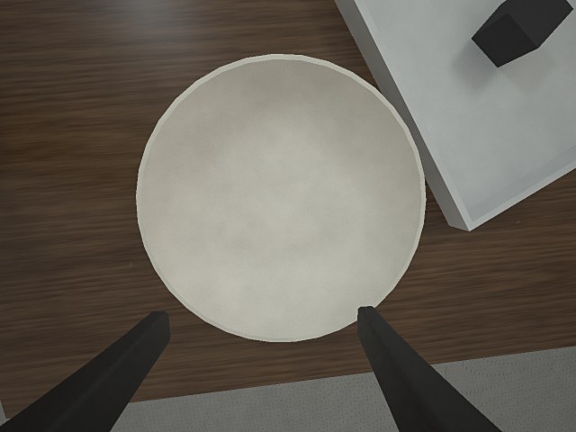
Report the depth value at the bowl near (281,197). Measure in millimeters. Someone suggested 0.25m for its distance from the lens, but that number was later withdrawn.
about 206 mm
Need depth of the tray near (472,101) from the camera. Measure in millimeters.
about 203 mm
